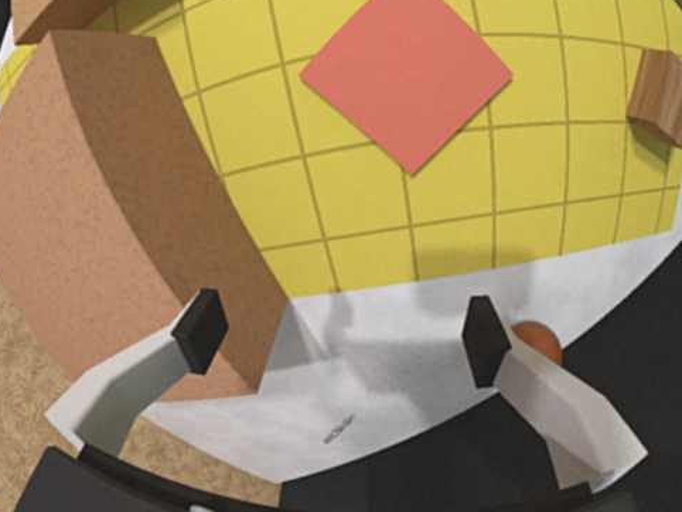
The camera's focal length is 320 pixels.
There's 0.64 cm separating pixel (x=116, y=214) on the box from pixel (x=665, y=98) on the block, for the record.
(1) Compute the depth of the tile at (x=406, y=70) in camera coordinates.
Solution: 14.3 cm
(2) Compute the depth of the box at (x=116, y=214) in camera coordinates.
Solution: 10.7 cm
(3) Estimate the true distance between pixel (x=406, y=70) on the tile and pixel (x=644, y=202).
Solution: 21.2 cm
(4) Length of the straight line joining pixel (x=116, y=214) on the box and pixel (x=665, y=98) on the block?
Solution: That 0.64 cm doesn't fit this picture. I'd estimate 29.9 cm.
